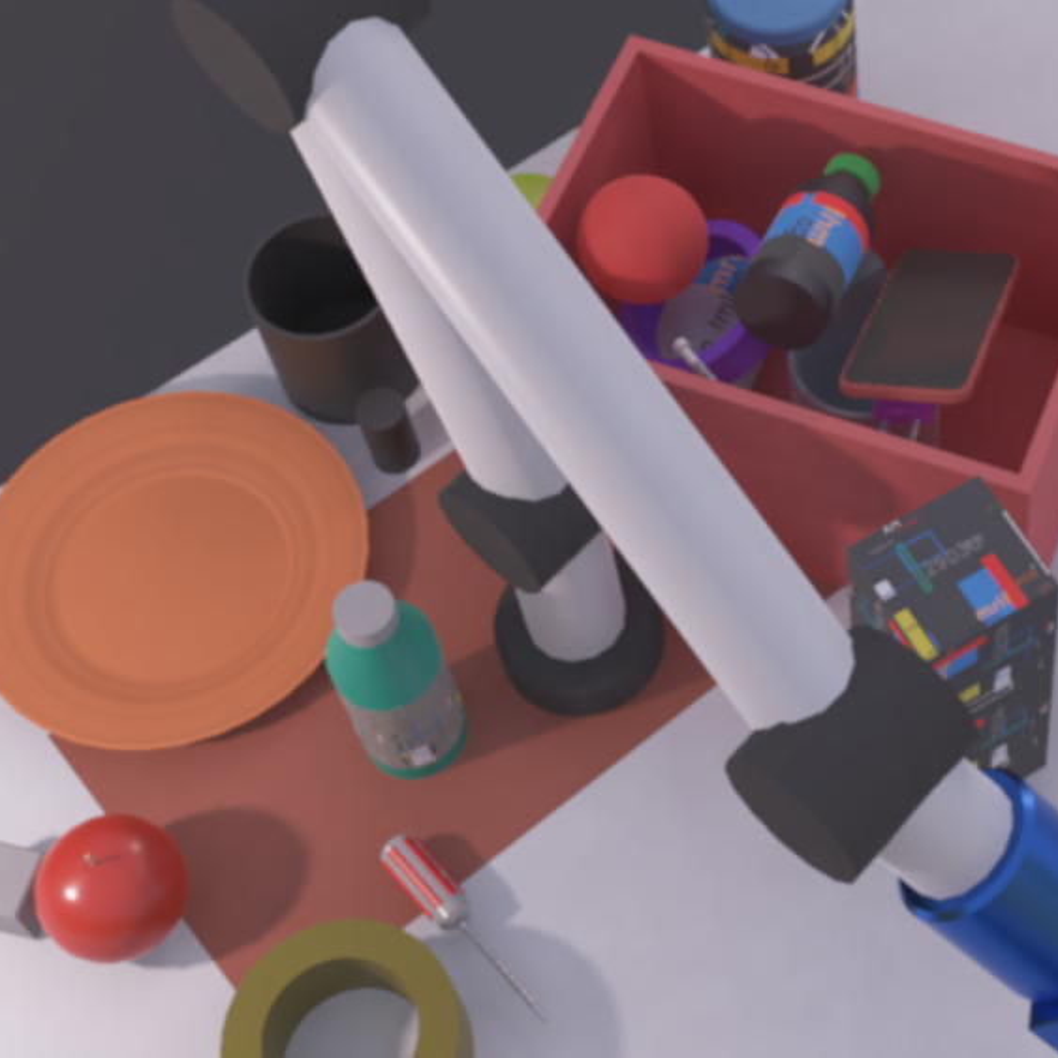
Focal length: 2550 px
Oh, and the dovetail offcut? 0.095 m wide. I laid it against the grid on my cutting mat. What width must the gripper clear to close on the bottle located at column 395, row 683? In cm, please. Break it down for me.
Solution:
Depth ≈ 127.1 cm
Endpoints: (345, 702), (442, 656)
Apparent size = √((442 - 345)² + (702 - 656)²) = 107 px
Real size = depth · apparent size / focal length = 127.1 · 107 / 2550 = 5.3 cm
